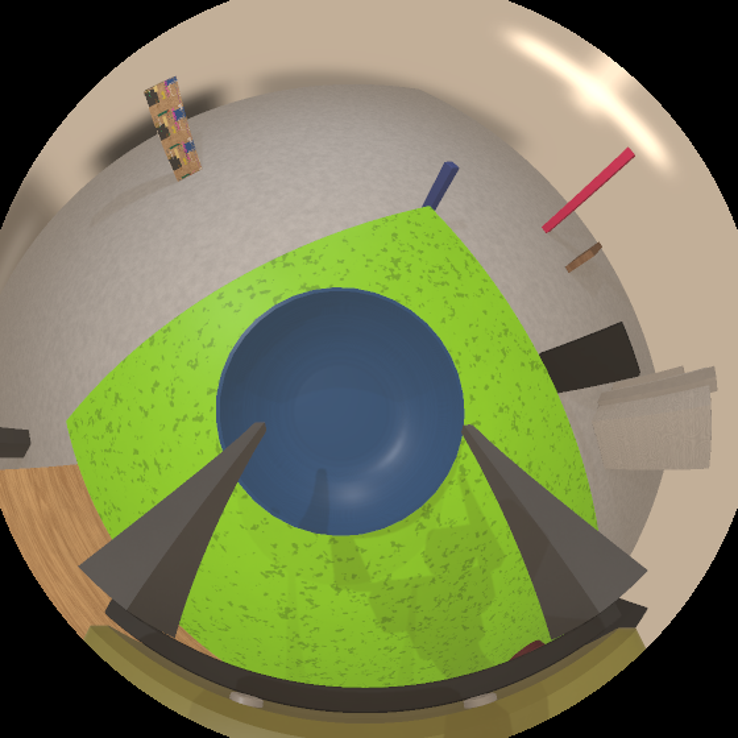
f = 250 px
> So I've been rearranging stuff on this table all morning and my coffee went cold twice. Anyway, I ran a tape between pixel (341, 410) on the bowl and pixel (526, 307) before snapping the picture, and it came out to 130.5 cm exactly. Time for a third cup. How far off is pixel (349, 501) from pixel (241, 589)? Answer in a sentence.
It comes to 10.8 cm.
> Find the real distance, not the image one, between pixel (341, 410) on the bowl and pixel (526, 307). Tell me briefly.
130.5 cm
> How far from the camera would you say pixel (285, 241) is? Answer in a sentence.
The camera is 89.6 cm from pixel (285, 241).
